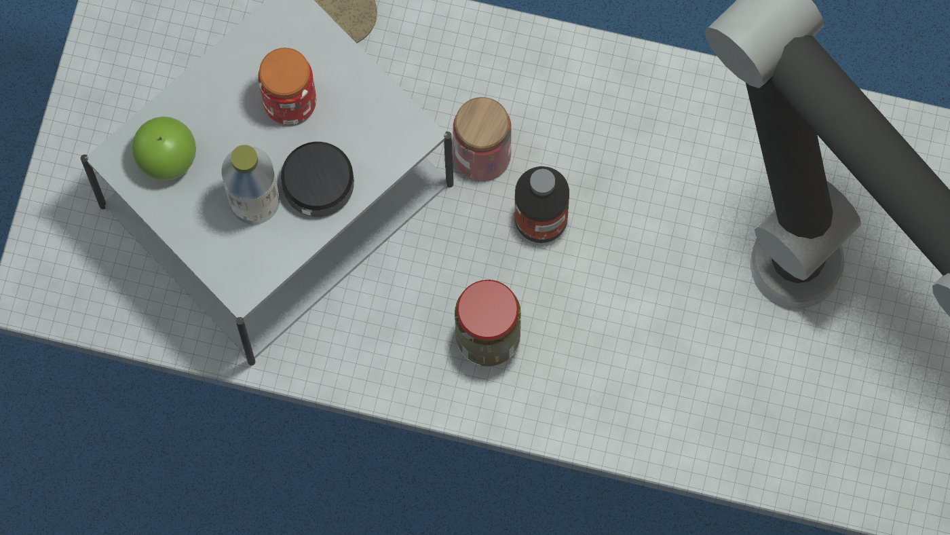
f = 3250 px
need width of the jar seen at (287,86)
0.06 m

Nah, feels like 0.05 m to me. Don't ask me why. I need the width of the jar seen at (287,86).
I'd say 0.06 m.

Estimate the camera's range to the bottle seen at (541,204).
Close to 3.92 m.

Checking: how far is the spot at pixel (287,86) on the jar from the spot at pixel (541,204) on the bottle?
I get 0.36 m.

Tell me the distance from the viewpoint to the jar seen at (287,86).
Maybe 3.78 m.

